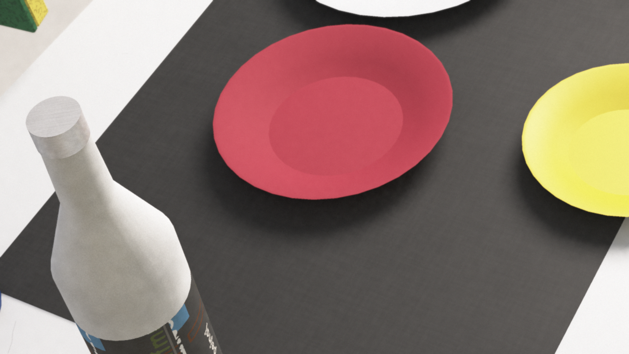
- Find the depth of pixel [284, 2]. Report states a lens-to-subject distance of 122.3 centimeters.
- 122.3 centimeters.
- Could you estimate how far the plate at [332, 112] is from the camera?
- Approx. 111.6 centimeters.
